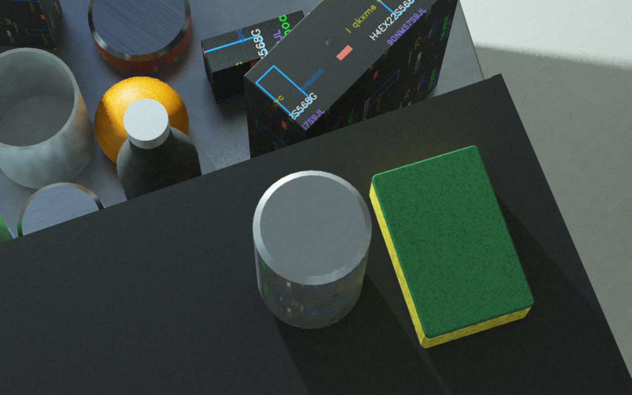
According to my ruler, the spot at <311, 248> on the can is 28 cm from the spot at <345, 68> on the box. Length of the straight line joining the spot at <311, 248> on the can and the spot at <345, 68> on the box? 28 cm
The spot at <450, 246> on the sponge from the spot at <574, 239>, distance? 138.9 cm
